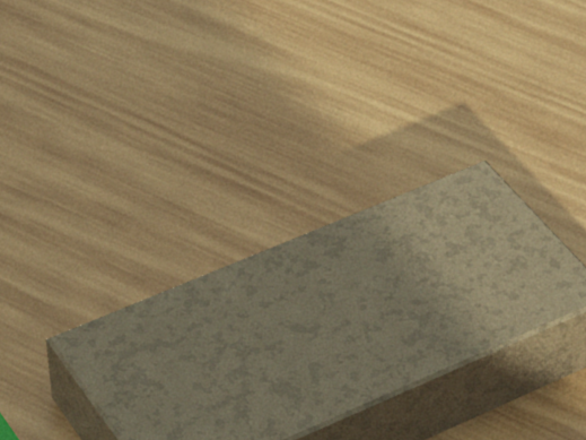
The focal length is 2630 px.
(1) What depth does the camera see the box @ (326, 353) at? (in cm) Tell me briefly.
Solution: Its depth is about 56.6 centimetres.
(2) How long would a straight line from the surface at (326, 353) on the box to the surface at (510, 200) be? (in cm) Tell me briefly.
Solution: 6.4 centimetres
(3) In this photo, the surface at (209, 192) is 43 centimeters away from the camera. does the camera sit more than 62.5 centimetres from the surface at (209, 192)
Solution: No
